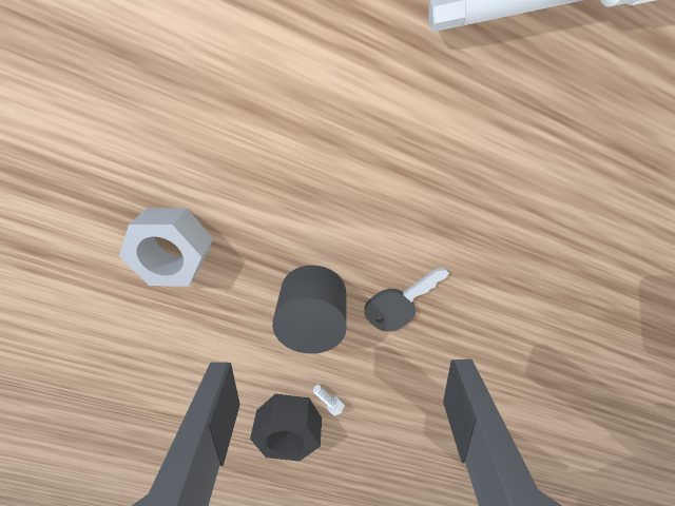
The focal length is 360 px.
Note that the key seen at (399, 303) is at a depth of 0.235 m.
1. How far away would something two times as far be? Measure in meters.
0.47 m
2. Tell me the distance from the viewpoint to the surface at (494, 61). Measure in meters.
about 0.166 m
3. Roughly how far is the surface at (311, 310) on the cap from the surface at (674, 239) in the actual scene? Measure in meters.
about 0.218 m
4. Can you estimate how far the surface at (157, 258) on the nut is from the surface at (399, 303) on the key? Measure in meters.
about 0.152 m
